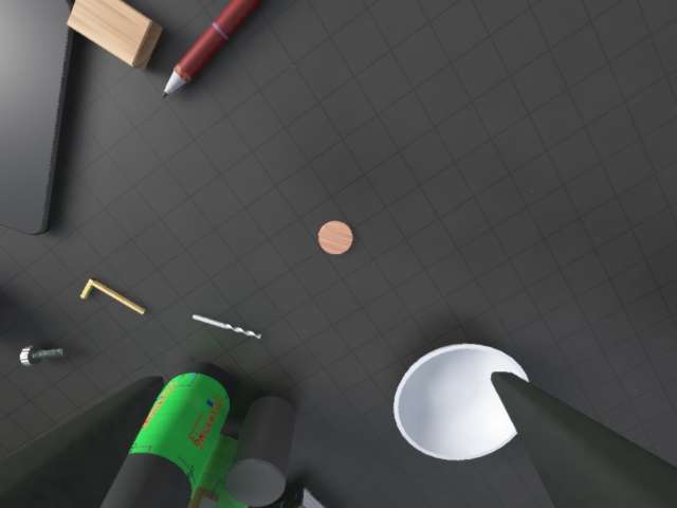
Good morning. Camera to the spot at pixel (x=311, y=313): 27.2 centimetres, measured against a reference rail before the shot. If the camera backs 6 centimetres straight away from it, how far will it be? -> 33.2 centimetres
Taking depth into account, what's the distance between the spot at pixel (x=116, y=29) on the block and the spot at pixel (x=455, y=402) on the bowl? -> approx. 34.1 centimetres
